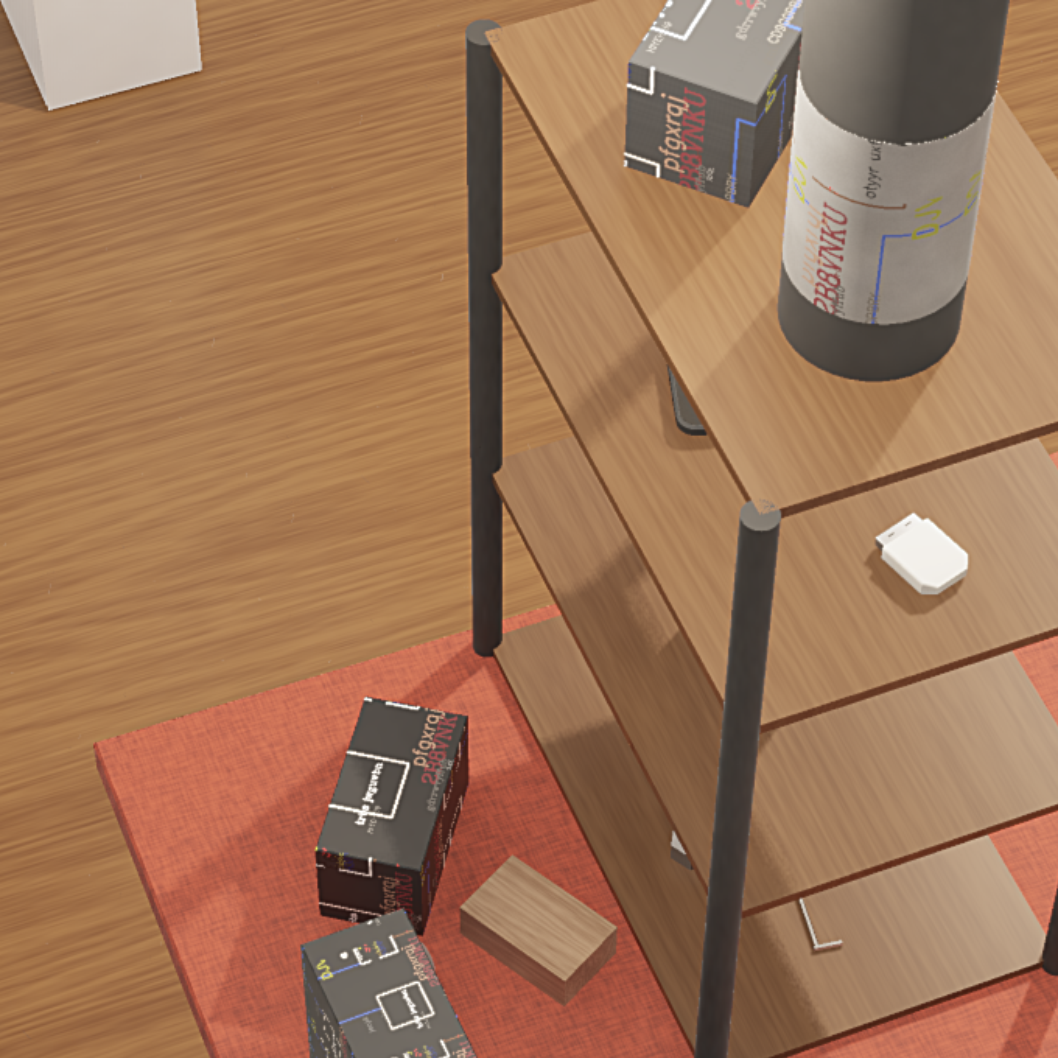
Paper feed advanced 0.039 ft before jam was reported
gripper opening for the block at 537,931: 0.2 ft.
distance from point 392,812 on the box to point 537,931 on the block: 0.4 ft.
